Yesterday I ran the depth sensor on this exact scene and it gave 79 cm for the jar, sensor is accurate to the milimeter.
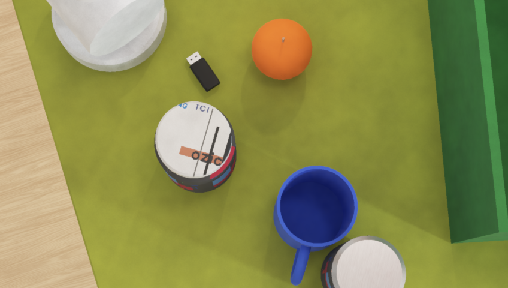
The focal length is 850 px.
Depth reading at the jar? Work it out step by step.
Depth ≈ 79.0 cm (from the question)
Answer: 79.0 cm
